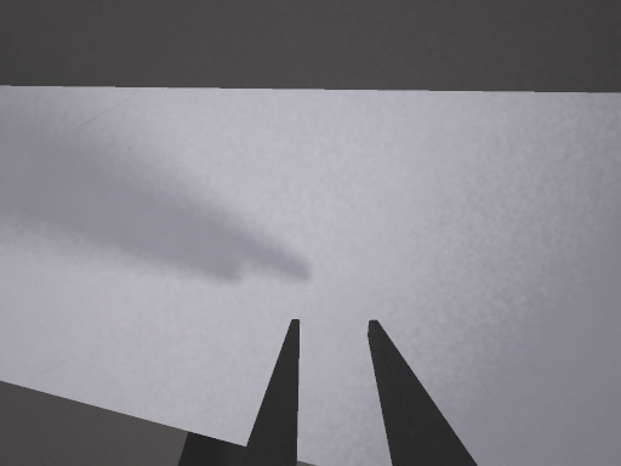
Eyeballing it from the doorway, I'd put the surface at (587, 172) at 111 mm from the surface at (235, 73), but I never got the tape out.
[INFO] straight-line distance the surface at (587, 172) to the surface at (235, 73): 174 mm
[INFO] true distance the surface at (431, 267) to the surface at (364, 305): 41 mm
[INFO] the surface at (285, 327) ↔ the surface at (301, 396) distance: 51 mm
